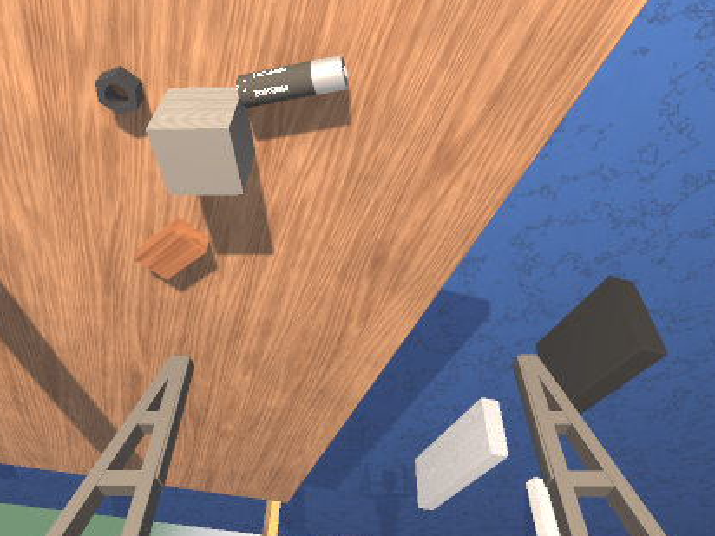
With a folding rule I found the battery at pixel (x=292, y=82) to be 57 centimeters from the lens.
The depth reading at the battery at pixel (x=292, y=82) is 57 centimeters.
